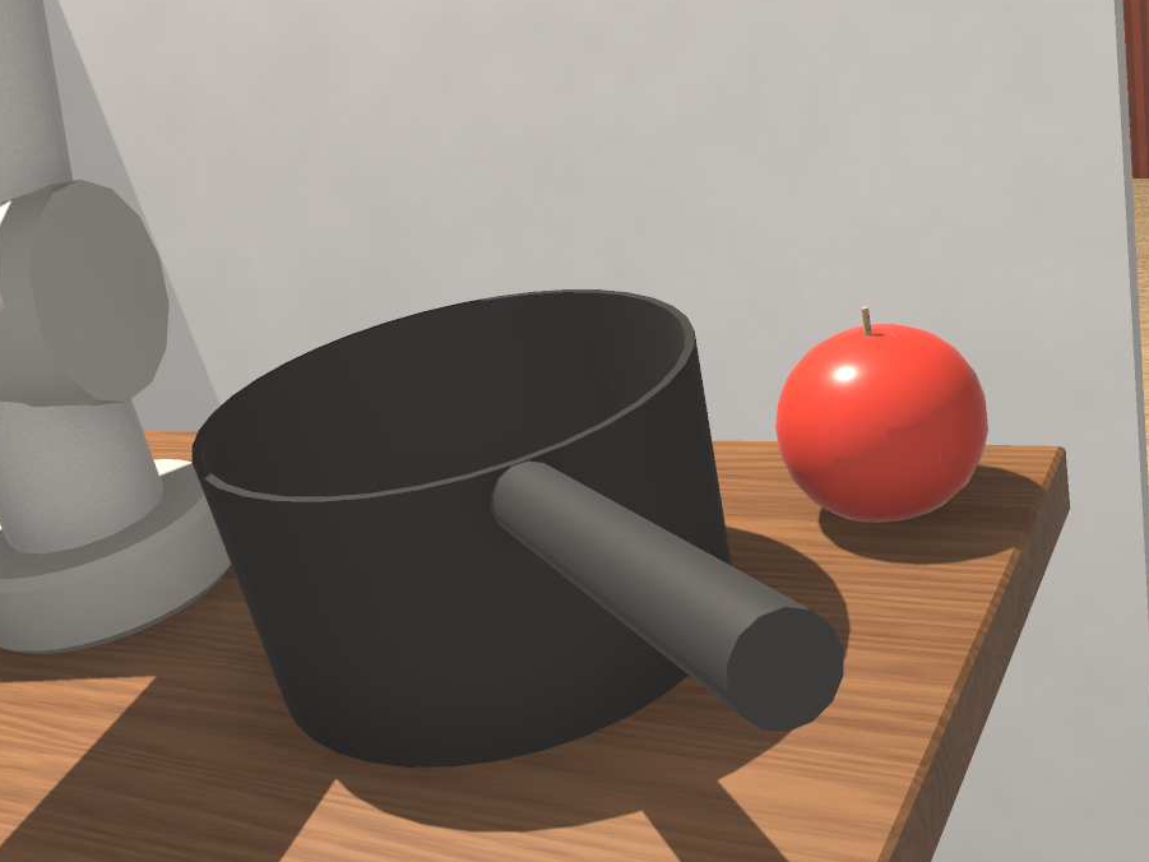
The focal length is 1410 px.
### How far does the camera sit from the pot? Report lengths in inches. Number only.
15.8

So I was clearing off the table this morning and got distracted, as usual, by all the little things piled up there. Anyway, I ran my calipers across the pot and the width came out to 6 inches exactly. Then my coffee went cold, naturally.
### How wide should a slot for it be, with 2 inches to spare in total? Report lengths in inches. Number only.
8

